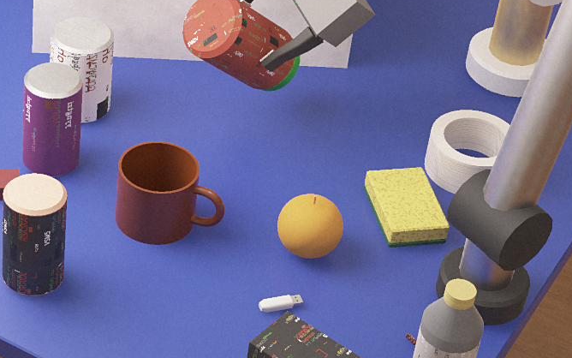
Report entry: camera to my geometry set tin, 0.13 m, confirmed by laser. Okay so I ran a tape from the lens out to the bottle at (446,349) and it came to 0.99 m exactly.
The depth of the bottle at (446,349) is 0.99 m.
